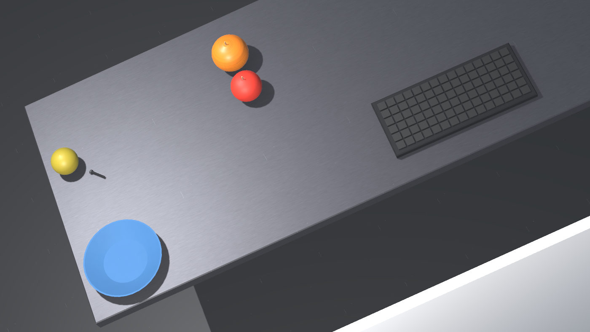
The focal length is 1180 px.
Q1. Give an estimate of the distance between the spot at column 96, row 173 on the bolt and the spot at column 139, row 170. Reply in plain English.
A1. Between the spot at column 96, row 173 on the bolt and the spot at column 139, row 170, the distance is 0.09 m.

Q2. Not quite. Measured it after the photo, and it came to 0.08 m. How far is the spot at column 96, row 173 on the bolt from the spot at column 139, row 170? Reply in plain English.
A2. The Euclidean distance from the spot at column 96, row 173 on the bolt to the spot at column 139, row 170 measures 0.08 m.

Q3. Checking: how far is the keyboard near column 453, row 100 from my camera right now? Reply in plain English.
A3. The distance from the camera to the keyboard near column 453, row 100 is 2.05 m.

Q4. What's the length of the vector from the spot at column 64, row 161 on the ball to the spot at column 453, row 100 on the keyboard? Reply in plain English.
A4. Taking depth into account, the spot at column 64, row 161 on the ball and the spot at column 453, row 100 on the keyboard are 0.7 m apart.

